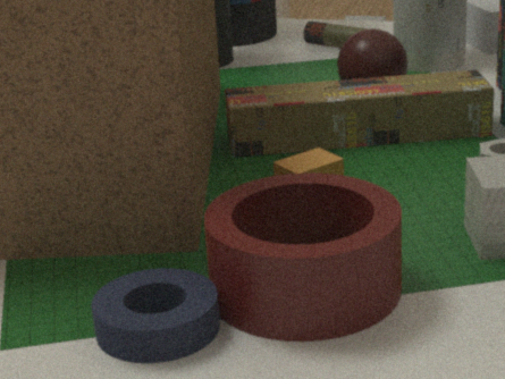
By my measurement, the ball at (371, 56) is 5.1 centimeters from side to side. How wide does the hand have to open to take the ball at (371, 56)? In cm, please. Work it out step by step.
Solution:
True size = 5.1 cm (from the question)
No estimate is needed, so the answer is 5.1 cm.
